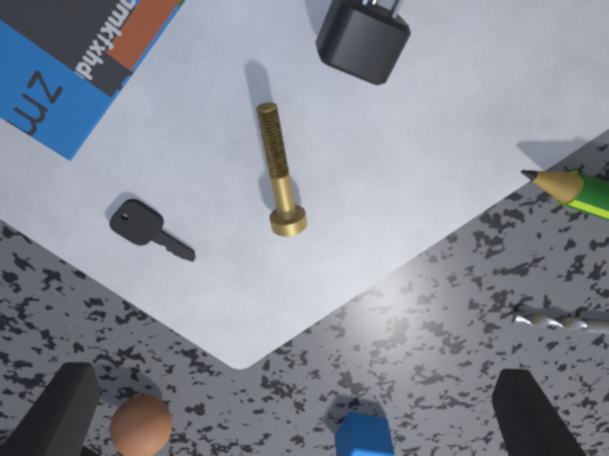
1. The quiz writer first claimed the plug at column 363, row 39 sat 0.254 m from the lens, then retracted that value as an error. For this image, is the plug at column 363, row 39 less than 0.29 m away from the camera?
yes
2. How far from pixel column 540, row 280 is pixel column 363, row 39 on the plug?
0.197 m
